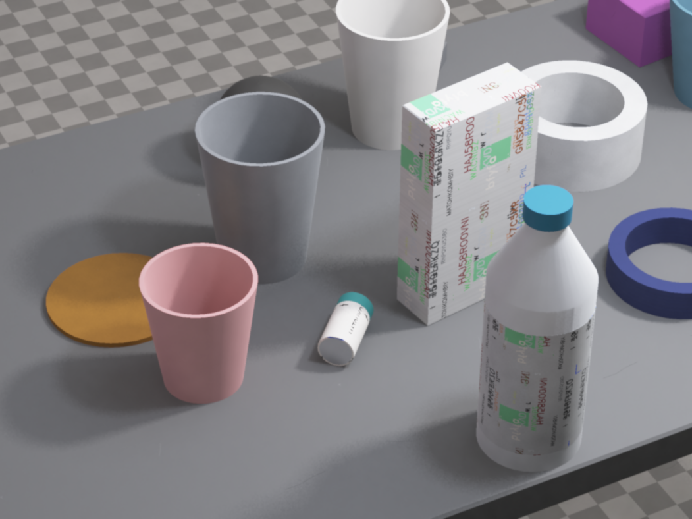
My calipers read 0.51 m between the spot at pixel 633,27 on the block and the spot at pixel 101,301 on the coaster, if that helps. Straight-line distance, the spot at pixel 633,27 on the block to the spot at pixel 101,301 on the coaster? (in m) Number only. 0.51
